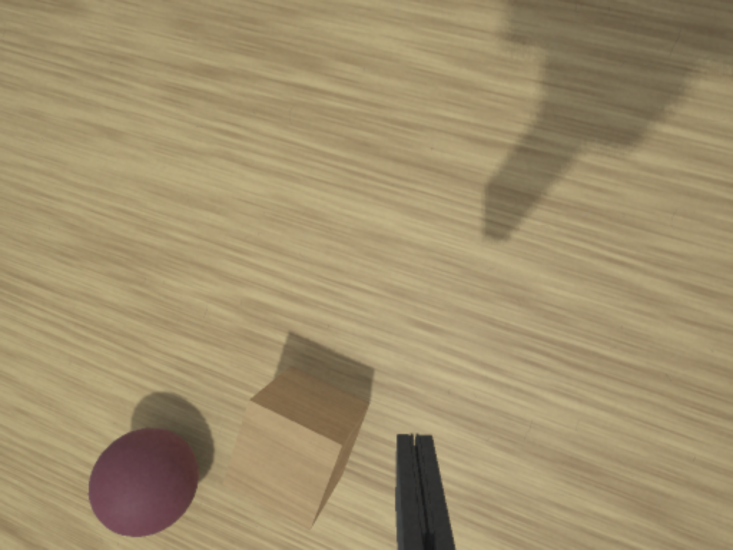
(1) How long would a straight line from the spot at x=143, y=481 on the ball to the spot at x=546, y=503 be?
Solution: 20.4 cm
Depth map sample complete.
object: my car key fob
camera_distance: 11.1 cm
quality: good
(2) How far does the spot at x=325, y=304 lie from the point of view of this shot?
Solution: 27.8 cm
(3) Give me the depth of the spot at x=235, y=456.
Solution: 25.1 cm
